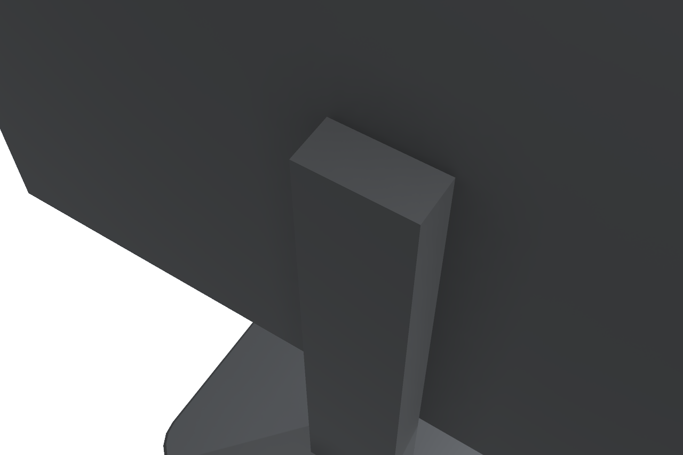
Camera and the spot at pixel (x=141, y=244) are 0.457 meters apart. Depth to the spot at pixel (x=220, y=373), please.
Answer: 0.49 meters from the camera.
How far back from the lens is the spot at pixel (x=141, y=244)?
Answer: The depth is 0.457 meters.
